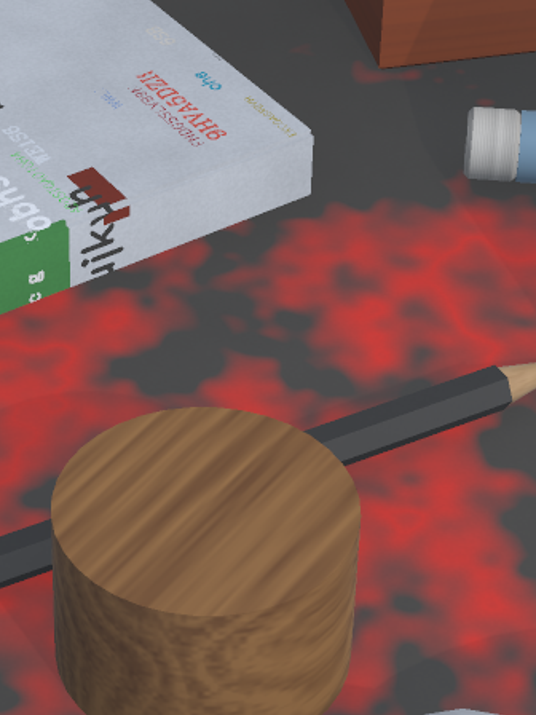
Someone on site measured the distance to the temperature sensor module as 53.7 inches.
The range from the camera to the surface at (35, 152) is 20 inches.
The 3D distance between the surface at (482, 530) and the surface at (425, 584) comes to 0.7 inches.
